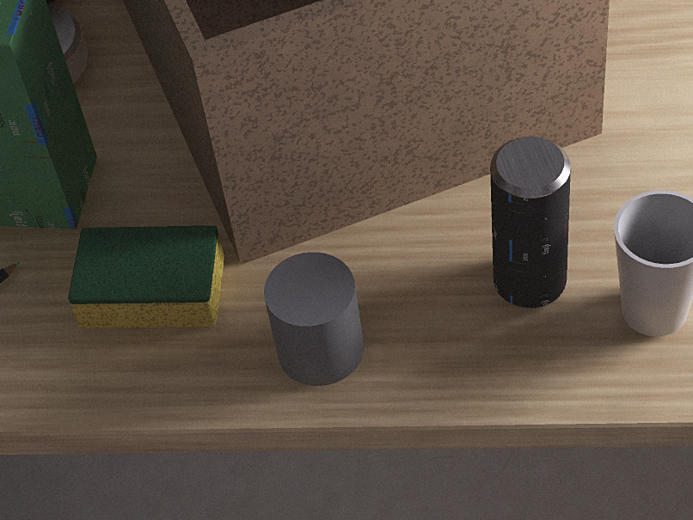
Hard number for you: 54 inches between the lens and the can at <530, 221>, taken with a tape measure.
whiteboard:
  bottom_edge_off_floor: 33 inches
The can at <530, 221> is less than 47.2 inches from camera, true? no
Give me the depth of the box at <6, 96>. 56.6 inches
